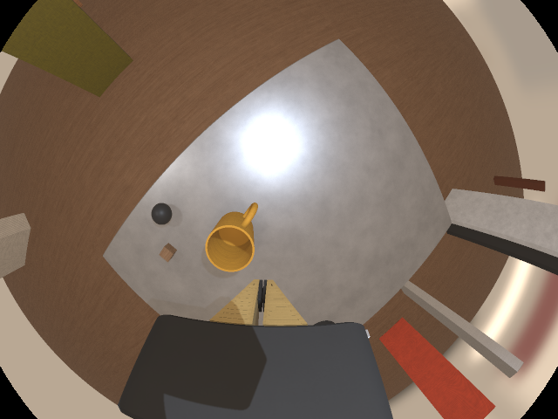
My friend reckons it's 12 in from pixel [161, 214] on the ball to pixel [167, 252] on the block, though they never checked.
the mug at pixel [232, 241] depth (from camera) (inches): 15
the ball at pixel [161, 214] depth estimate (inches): 13
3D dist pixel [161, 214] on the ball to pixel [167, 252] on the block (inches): 3
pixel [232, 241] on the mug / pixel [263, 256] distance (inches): 3
